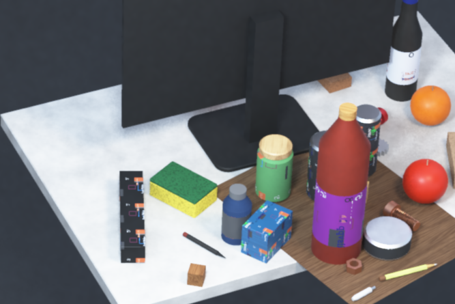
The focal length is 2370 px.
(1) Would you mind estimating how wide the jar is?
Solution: 0.06 metres.
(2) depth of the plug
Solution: 4.08 metres.
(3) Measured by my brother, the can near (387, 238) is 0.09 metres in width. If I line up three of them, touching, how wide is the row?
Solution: 0.27 metres.
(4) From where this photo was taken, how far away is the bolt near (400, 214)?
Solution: 4.49 metres.
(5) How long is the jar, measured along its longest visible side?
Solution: 0.13 metres.
